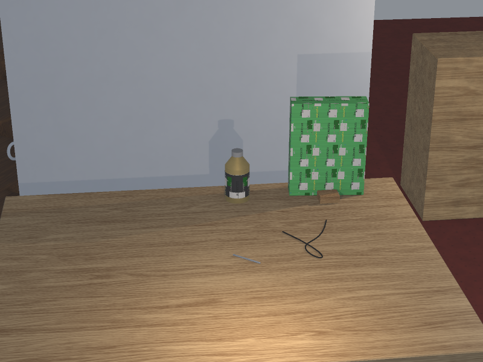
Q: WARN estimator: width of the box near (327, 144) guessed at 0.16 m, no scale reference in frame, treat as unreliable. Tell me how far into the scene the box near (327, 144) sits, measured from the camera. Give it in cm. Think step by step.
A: True size: about 19.9 cm
Edge pixels: (289, 144), (366, 146)
Size in pixels = sqrt((366 - 289)^2 + (146 - 144)^2) = 77 px
Focal length: about 950 px
Distance from the camera = focal length * true size / size in pixels = 950 * 19.9 / 77 = 245.5 cm
